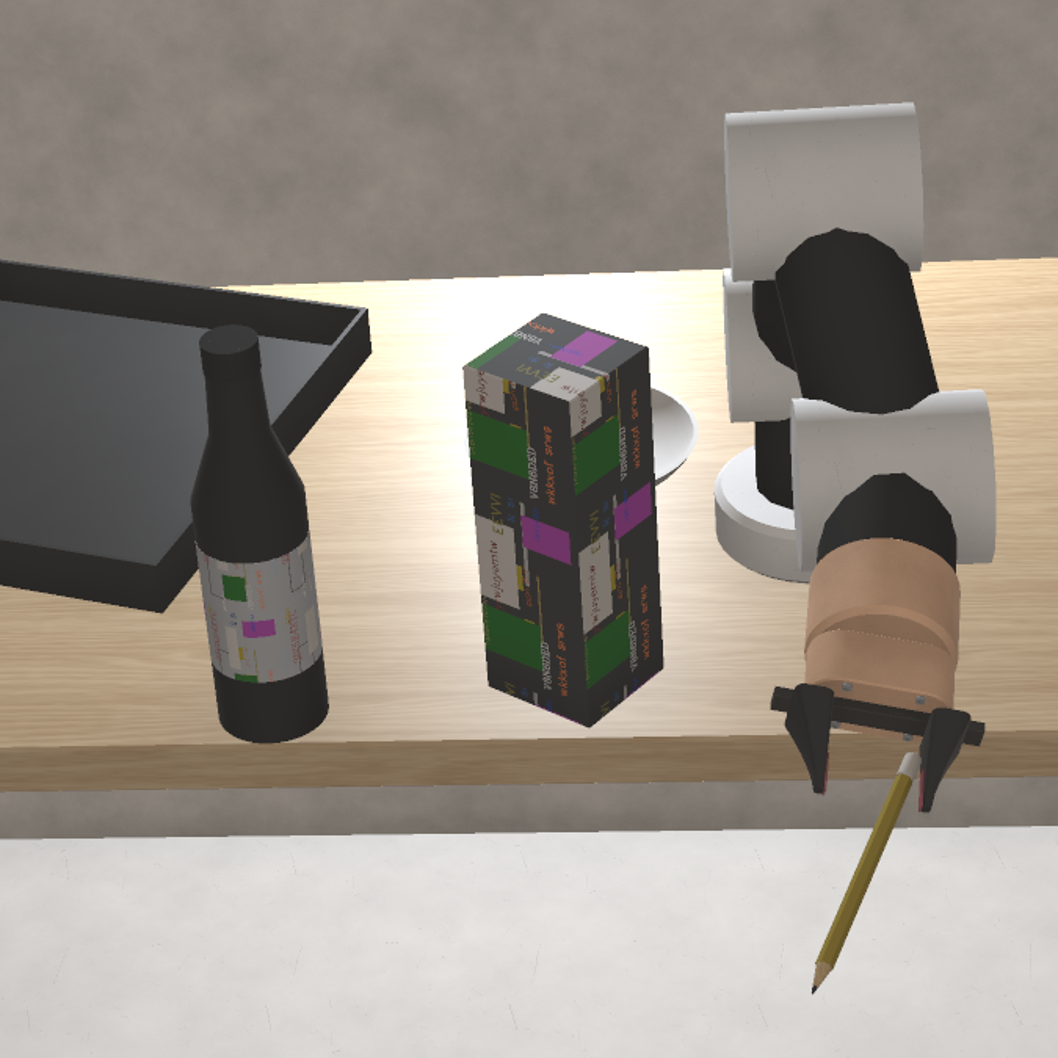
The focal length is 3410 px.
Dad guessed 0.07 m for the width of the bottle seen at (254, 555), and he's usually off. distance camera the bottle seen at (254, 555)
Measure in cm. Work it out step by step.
Actual size: about 5.9 cm
Edges: (194, 540), (308, 527)
Apparent size = sqrt((308 - 194)^2 + (540 - 527)^2) = 115 px
Distance from the camera = focal length * actual size / apparent size = 3410 * 5.9 / 115 = 174.9 cm
